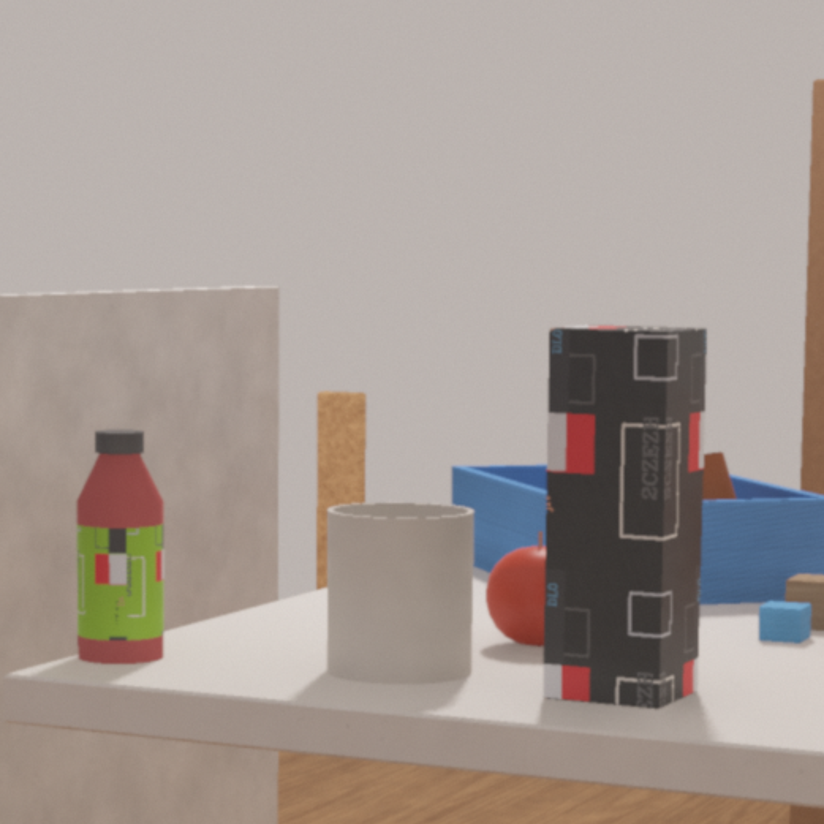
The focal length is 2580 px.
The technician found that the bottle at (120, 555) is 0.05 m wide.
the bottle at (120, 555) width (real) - 0.05 m
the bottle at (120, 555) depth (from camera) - 1.54 m
